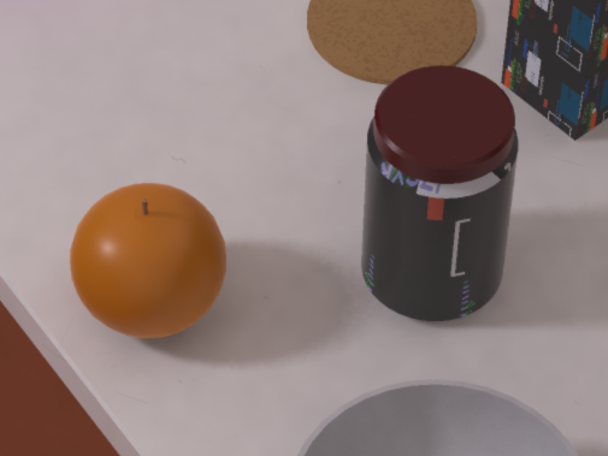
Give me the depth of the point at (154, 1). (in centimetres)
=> 135.4 centimeters
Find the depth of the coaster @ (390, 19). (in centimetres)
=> 134.1 centimeters
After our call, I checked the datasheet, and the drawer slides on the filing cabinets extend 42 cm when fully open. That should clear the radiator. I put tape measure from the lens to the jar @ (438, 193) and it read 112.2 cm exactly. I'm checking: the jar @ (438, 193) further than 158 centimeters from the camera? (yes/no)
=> no
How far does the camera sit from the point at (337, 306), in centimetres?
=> 121.1 centimeters
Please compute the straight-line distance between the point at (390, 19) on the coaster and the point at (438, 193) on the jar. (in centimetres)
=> 24.3 centimeters
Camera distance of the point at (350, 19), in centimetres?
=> 134.1 centimeters
